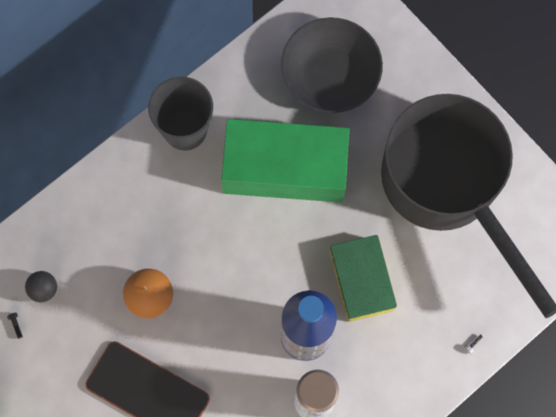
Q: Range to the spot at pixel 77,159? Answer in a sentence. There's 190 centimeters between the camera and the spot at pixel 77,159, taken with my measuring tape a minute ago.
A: The camera sees the spot at pixel 77,159 at a depth of 190 centimeters.
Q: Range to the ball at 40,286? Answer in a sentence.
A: The ball at 40,286 has a depth from the camera of 125 centimeters.
